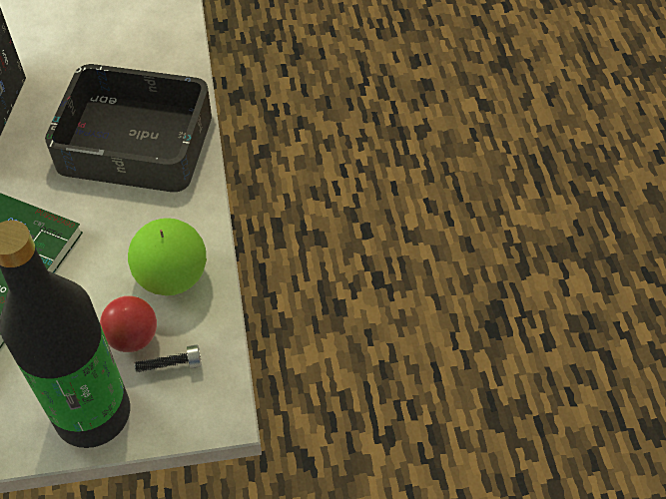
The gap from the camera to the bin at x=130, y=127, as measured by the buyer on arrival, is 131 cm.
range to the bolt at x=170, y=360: 109 cm
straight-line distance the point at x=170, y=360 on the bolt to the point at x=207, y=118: 38 cm
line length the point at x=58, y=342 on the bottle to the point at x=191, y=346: 25 cm
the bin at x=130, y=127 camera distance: 131 cm
